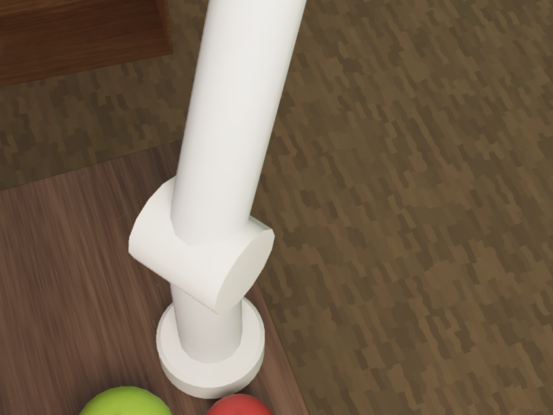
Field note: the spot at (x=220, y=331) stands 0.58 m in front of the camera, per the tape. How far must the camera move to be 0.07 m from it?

0.51 m.

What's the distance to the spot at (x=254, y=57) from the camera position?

0.42 m.

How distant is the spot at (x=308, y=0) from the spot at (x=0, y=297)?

1.01 m.

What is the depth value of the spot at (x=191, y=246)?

0.5 m.

